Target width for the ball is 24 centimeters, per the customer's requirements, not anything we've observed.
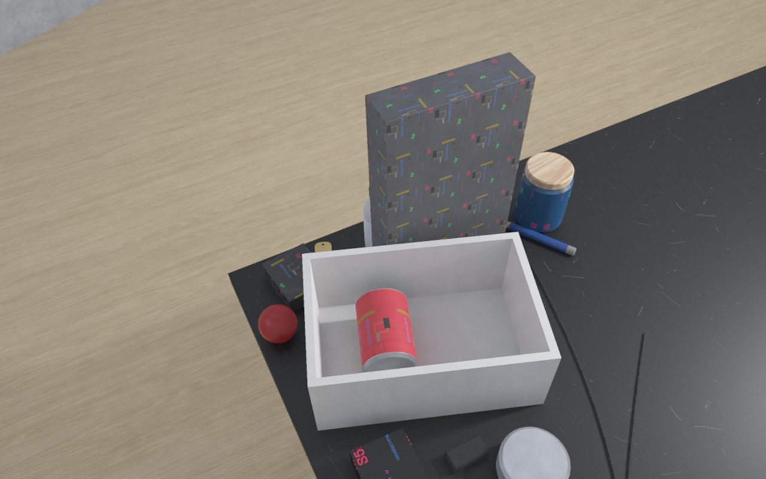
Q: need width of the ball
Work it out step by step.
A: Depth ≈ 86.9 cm
Endpoints: (258, 323), (297, 323)
Size in pixels = 297 - 258 = 39 px
Focal length ≈ 620 px
Real size = depth × size in pixels / focal length = 86.9 × 39 / 620 = 5.5 cm
